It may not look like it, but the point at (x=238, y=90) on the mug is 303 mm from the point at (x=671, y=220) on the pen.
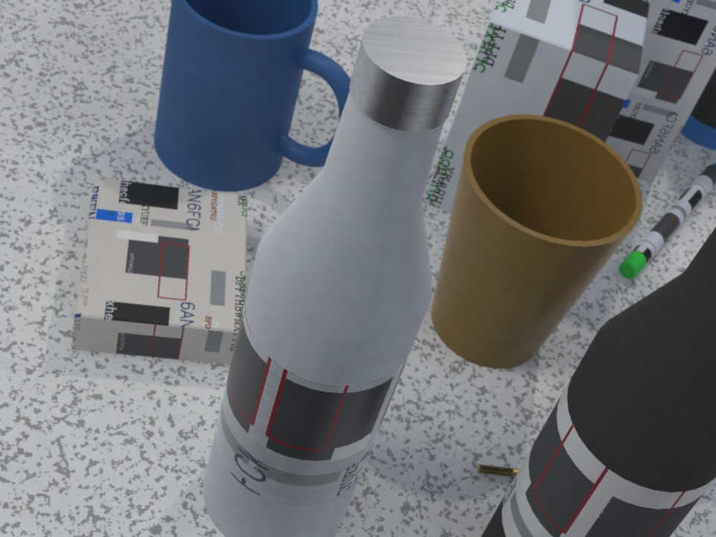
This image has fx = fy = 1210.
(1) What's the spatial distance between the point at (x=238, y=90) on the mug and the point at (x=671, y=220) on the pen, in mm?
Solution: 303 mm
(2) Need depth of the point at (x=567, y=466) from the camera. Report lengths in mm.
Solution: 497 mm
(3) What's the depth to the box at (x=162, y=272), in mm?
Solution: 641 mm
